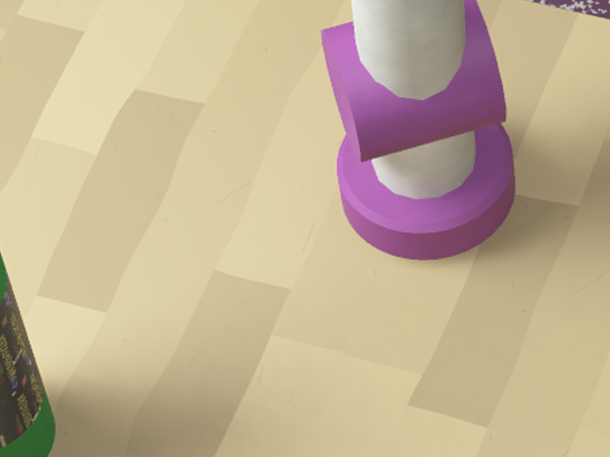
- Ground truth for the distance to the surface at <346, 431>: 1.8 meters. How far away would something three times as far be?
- It works out to 5.4 meters.
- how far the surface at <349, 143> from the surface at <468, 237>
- Straight line: 0.1 meters.
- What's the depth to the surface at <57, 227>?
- 1.9 meters.
